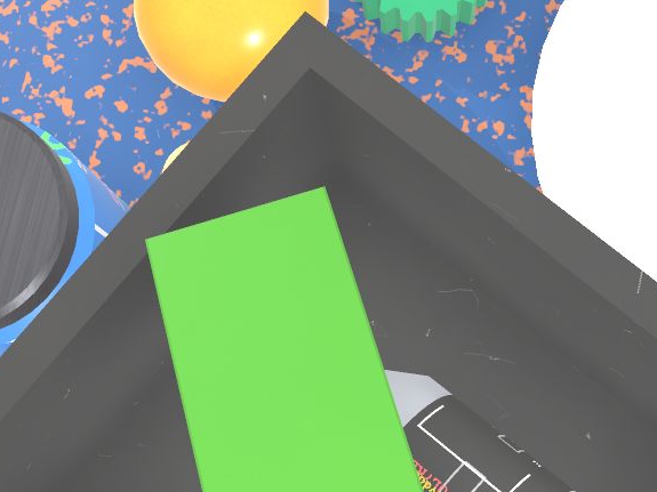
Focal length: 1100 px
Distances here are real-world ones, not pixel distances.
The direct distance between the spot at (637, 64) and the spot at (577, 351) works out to 120mm.
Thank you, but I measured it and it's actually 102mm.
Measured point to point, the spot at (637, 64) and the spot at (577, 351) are 102mm apart.
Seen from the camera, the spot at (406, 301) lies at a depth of 355mm.
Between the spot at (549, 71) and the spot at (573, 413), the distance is 109mm.
